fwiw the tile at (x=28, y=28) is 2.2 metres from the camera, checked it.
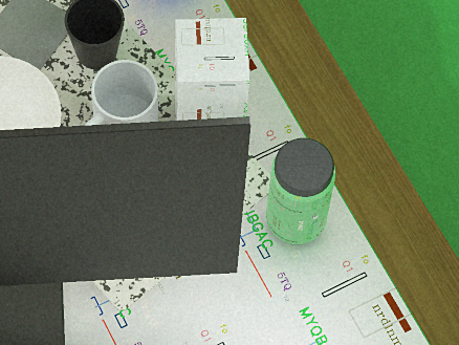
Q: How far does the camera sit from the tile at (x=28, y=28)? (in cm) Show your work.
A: Distance = 220.0 cm, as given
No estimate is needed, so the answer is 220.0 cm.
